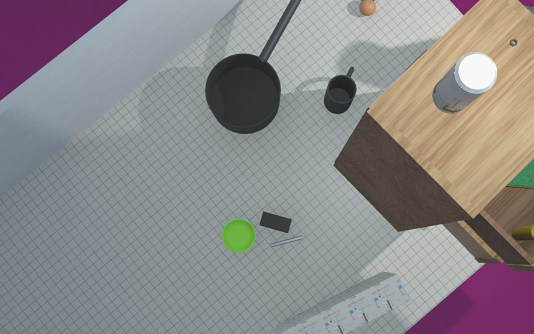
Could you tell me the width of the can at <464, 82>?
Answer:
It measures about 50 millimeters.
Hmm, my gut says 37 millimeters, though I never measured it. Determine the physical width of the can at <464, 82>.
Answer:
I'd say 50 millimeters.
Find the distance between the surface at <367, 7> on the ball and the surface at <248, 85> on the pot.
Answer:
About 335 millimeters apart.
